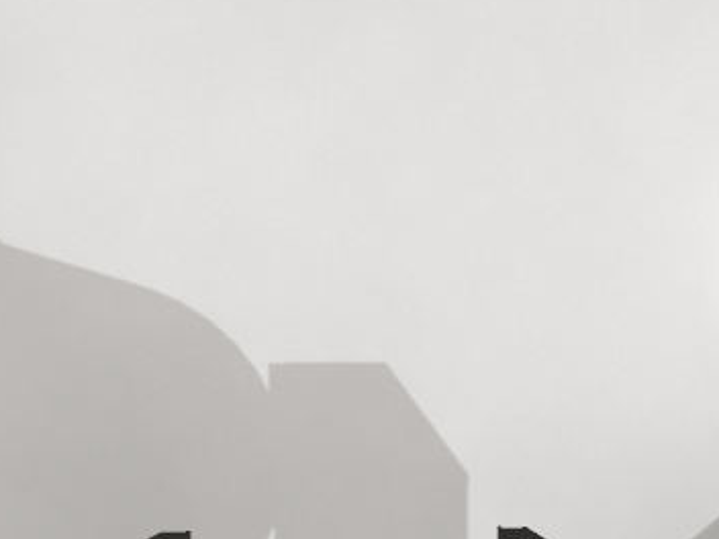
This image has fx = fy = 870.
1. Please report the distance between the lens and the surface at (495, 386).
5.7 inches
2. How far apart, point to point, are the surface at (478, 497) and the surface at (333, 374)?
1.3 inches
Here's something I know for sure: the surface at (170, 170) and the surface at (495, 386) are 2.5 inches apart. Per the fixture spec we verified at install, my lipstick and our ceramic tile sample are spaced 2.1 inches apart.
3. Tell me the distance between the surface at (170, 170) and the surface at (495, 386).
2.5 inches
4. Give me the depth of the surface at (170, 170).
5.5 inches
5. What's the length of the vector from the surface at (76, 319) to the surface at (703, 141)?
4.1 inches
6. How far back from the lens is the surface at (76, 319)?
5.8 inches
